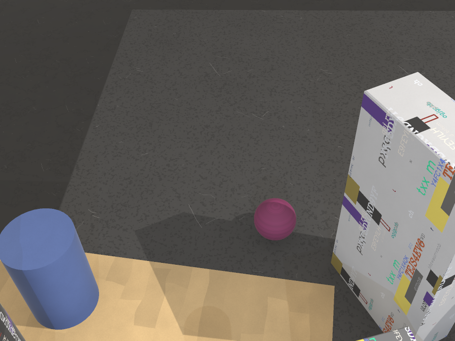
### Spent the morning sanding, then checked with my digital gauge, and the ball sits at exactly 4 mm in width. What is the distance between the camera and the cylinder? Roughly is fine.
36 cm

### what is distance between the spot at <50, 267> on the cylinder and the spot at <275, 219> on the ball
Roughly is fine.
18 cm

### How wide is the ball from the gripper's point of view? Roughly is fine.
I think there's been a mix-up: it looks like 4 cm, not 4 mm.

